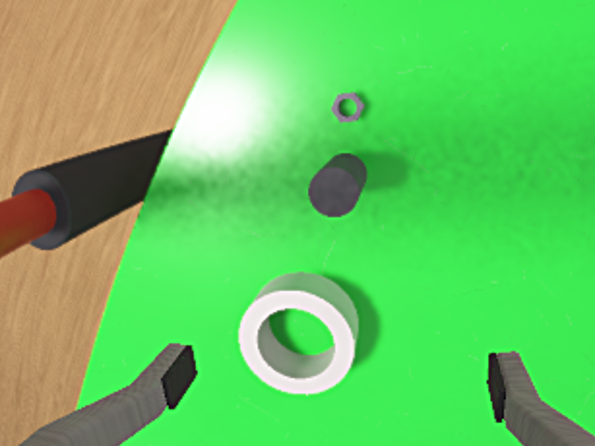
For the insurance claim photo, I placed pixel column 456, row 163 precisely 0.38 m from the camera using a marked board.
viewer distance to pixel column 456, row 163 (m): 0.38
